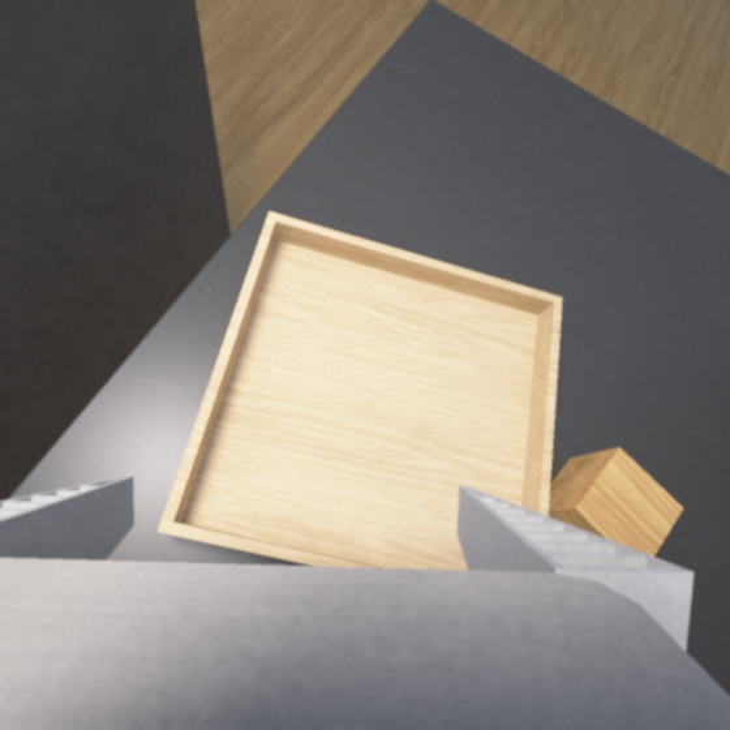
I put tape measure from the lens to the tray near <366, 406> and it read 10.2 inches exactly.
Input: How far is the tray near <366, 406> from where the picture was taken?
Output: 10.2 inches
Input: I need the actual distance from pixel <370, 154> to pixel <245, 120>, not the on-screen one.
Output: 40.1 inches
